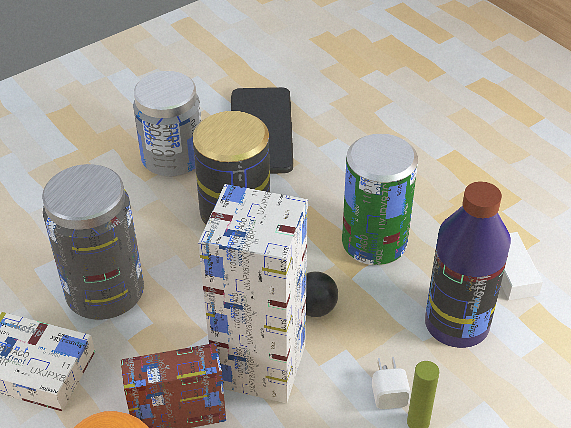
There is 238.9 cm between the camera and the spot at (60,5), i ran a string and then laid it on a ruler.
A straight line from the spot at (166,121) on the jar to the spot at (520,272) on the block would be 37.4 cm long.
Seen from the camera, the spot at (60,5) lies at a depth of 238.9 cm.
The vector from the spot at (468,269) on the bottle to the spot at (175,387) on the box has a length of 25.5 cm.
